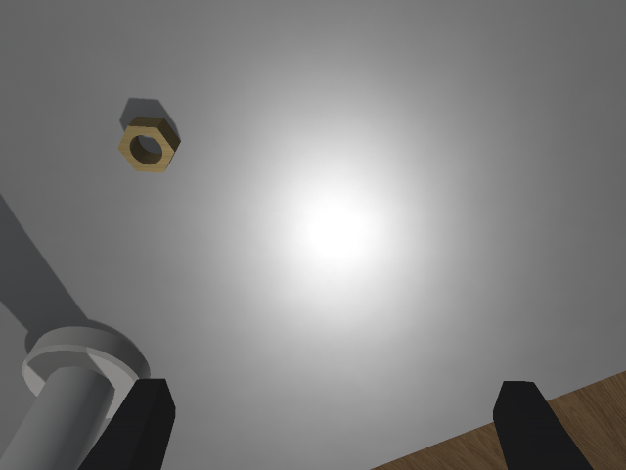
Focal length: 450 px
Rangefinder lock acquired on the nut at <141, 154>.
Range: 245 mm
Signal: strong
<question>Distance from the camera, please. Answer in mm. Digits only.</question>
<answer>245</answer>
